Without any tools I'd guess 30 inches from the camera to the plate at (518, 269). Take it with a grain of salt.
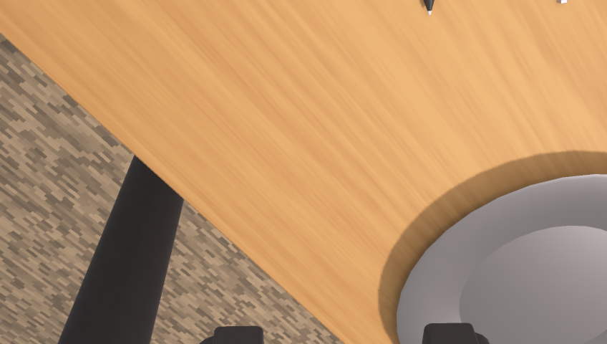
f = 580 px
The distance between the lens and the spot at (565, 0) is 13.6 inches.
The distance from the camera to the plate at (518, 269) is 18.2 inches.
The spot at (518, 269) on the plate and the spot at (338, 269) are 5.6 inches apart.
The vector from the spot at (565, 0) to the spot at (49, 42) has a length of 12.2 inches.
